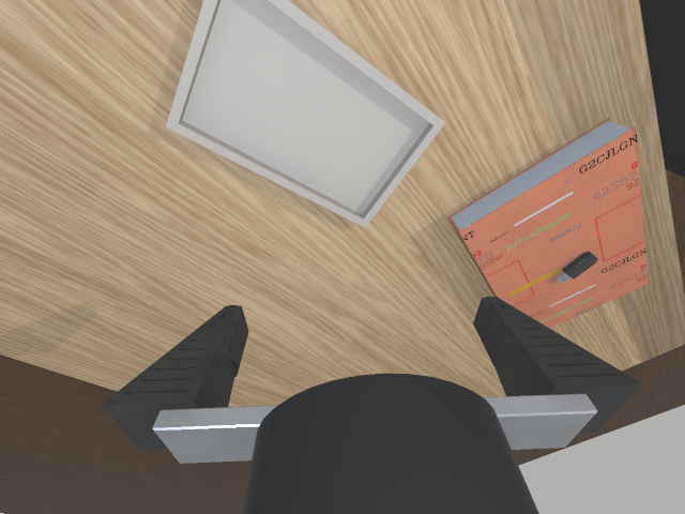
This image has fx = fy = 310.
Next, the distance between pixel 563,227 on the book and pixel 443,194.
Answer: 5.2 inches
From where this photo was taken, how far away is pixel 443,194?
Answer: 12.5 inches
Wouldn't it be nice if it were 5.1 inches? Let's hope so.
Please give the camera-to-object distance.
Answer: 12.5 inches
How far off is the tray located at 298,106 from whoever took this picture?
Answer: 9.8 inches
